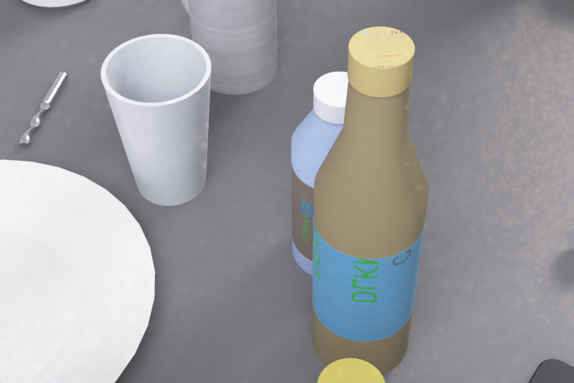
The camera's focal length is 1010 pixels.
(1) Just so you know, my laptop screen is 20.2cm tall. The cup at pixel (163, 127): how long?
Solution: The overall length of the cup at pixel (163, 127) works out to 11.7cm.
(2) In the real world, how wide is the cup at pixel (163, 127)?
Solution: The true width of the cup at pixel (163, 127) is 6.2cm.
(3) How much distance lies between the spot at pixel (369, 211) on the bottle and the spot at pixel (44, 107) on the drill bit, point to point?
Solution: Measured point to point, the spot at pixel (369, 211) on the bottle and the spot at pixel (44, 107) on the drill bit are 35.4cm apart.
